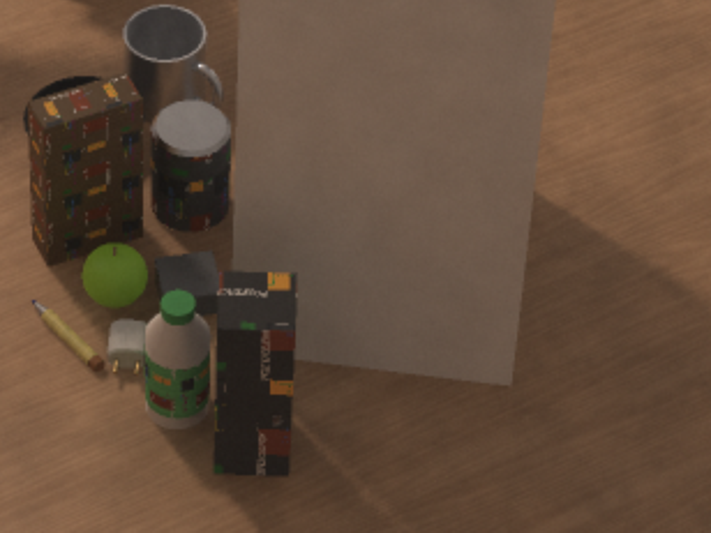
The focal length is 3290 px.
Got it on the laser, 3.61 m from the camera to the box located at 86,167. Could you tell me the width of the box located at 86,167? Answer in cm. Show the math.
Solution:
Distance: about 361.0 cm (your figure)
Endpoints: (32, 171), (142, 167)
Span in pixels = sqrt((142 - 32)^2 + (171 - 167)^2) = 110 px
True span = distance * span in pixels / focal length = 361.0 * 110 / 3290 = 12.1 cm
